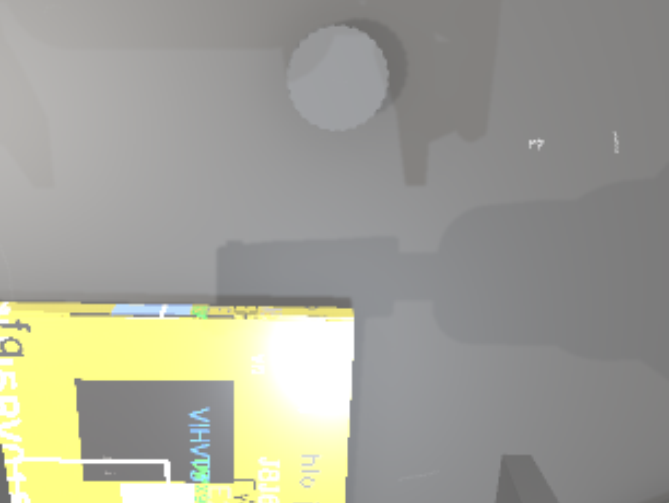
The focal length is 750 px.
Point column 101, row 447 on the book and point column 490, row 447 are 136mm apart.
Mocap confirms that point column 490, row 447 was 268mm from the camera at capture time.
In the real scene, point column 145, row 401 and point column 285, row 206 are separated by 79mm, point to point.
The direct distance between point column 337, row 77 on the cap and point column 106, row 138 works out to 73mm.
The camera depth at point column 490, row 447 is 268mm.
